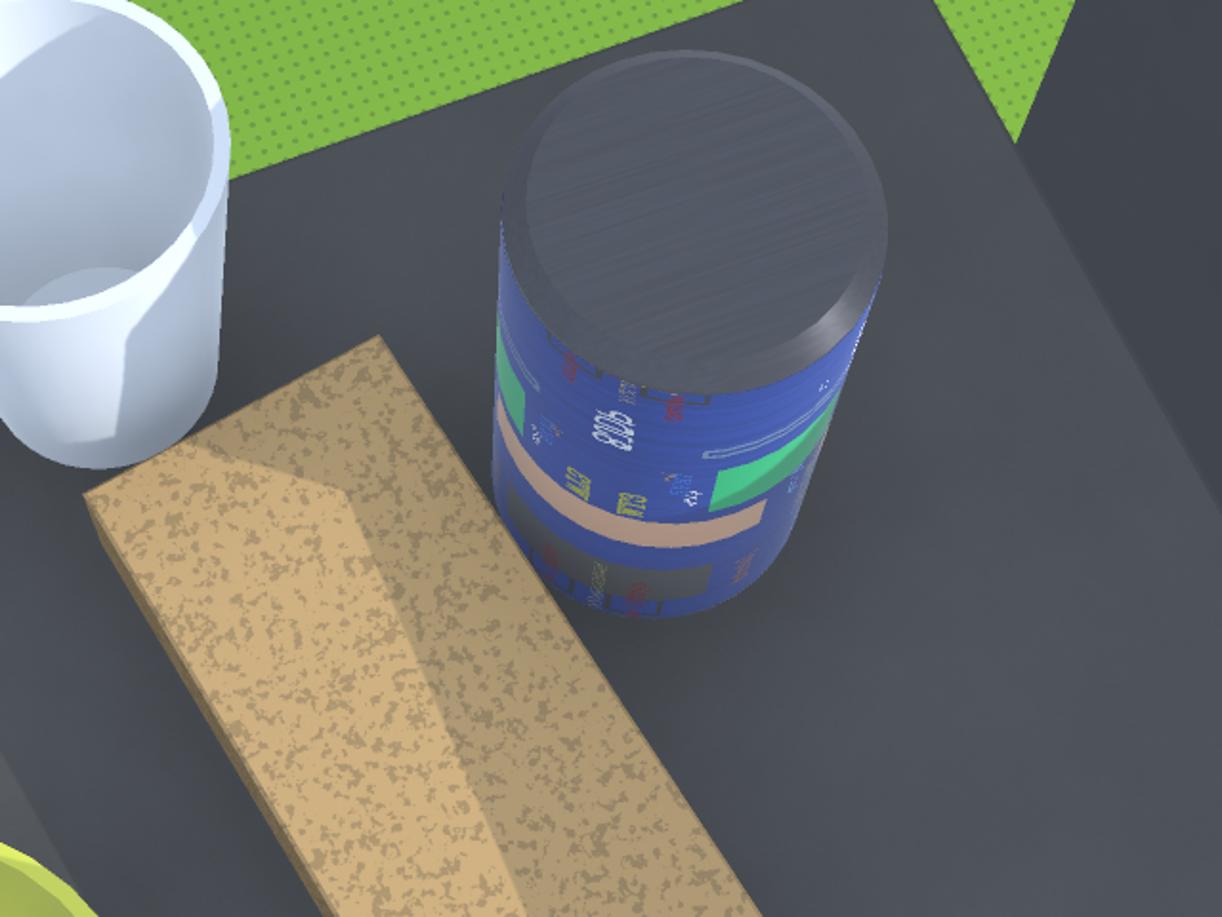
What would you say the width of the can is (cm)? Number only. 6.5
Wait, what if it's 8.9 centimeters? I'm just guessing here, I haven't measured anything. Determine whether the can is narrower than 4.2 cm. nope
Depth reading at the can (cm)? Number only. 40.2
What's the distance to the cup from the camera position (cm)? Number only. 51.5
